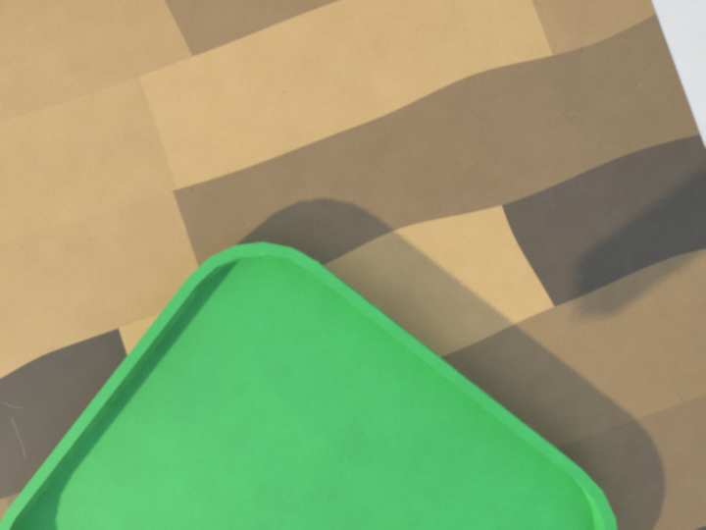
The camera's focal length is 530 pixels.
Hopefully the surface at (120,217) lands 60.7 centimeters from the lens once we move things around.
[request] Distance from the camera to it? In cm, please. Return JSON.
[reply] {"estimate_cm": 19.8}
